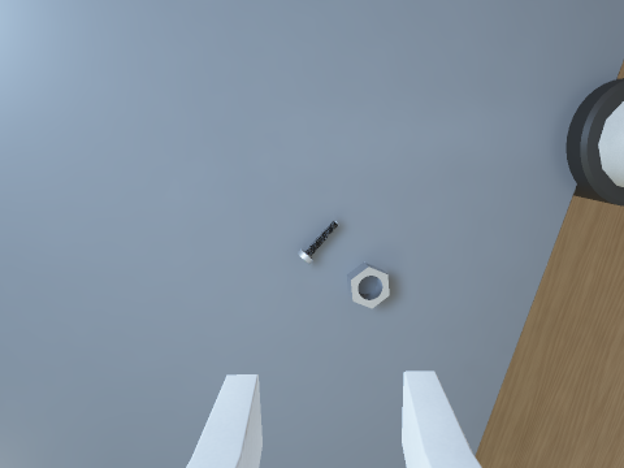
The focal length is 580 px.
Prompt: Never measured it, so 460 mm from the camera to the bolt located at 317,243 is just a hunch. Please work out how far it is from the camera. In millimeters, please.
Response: 383 mm

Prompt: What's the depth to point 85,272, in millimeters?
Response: 372 mm

